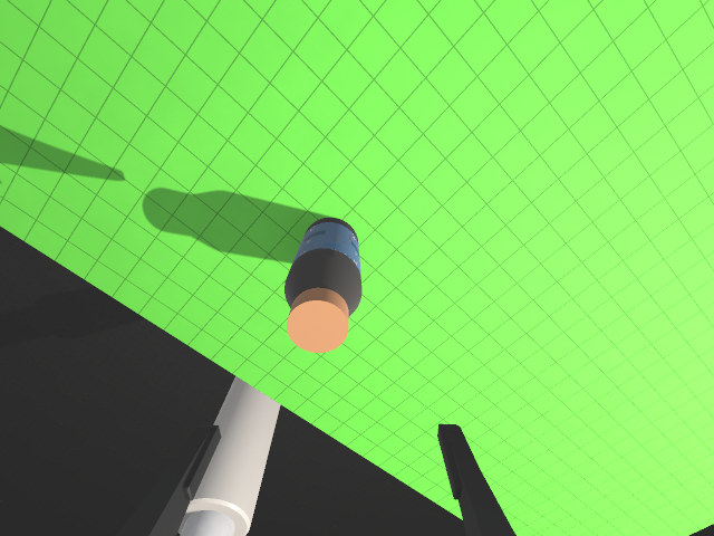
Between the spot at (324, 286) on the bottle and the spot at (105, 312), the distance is 1.38 m.
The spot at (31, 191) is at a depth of 0.25 m.
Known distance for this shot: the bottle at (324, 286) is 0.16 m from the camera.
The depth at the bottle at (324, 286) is 0.16 m.
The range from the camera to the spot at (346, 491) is 1.55 m.
